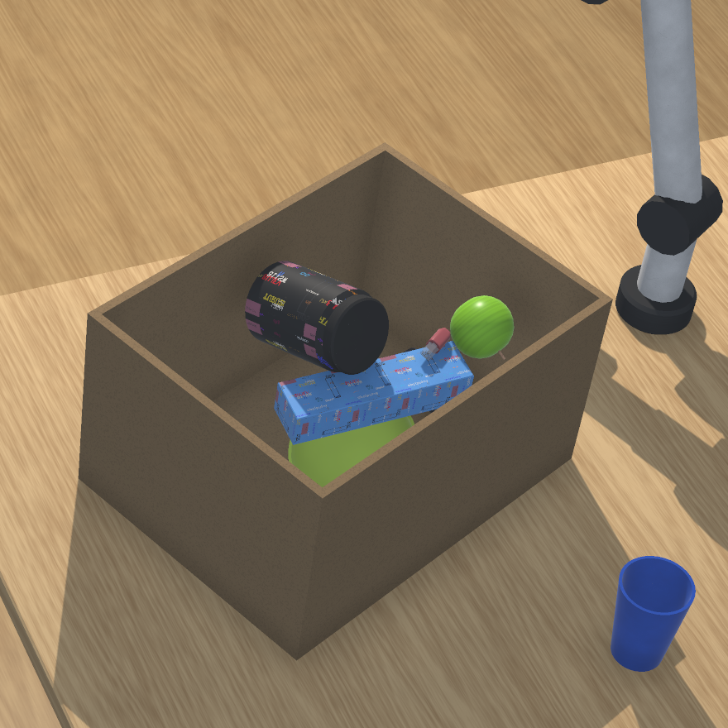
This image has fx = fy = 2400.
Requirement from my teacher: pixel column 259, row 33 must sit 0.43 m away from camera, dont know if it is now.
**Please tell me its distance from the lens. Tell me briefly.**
Pixel column 259, row 33 is at a depth of 4.25 m.

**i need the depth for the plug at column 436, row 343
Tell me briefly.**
The camera sees the plug at column 436, row 343 at a depth of 2.32 m.

